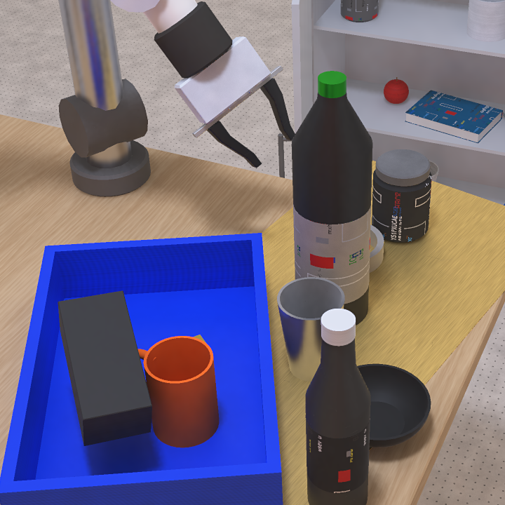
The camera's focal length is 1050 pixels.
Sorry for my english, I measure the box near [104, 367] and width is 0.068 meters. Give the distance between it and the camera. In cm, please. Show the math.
Actual span = 6.8 cm (as stated)
Opposite edges: (69, 374), (139, 359)
Apparent span = sqrt((139 - 69)^2 + (374 - 359)^2) = 72 px
Depth = focal length * actual span / apparent span = 1050 * 6.8 / 72 = 99.2 cm
